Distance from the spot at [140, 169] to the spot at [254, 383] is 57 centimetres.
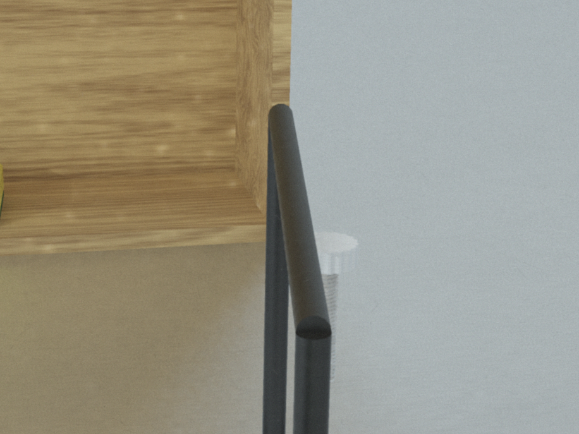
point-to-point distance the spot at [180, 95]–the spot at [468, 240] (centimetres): 39
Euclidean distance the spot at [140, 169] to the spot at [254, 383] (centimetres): 57
